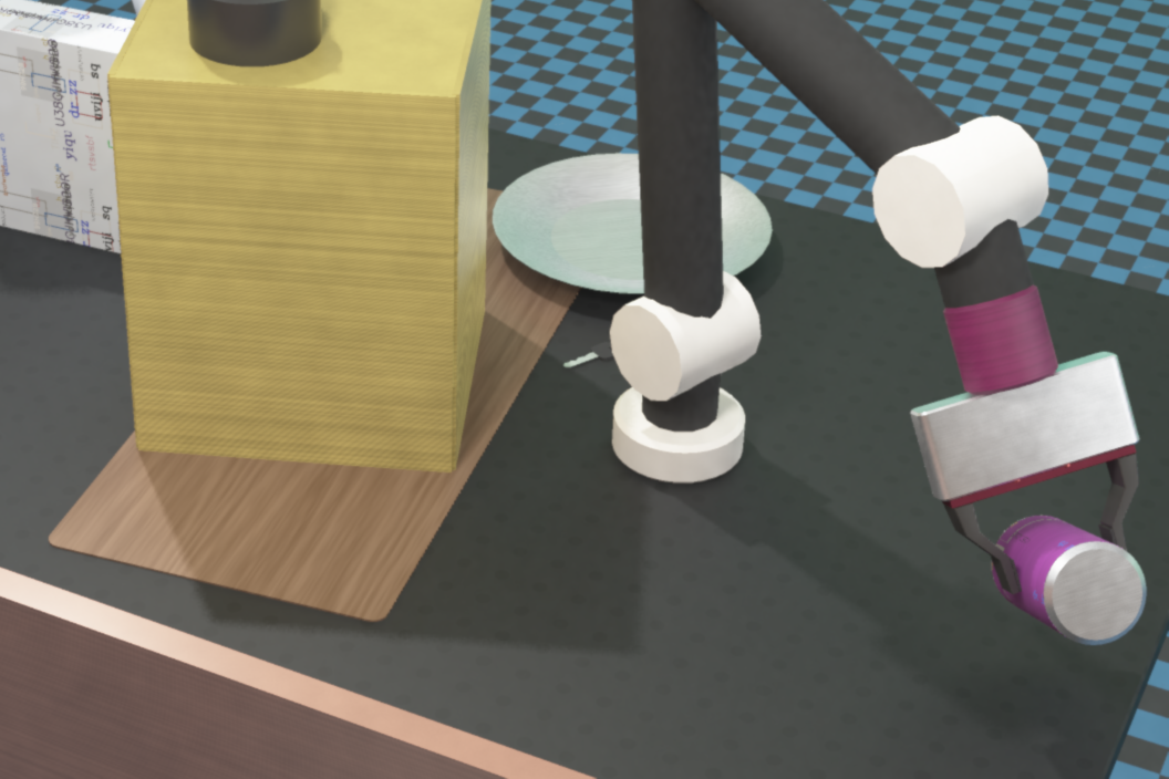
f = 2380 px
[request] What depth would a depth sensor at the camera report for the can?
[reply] 1.5 m
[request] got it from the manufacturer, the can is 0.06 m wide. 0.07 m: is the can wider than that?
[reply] No
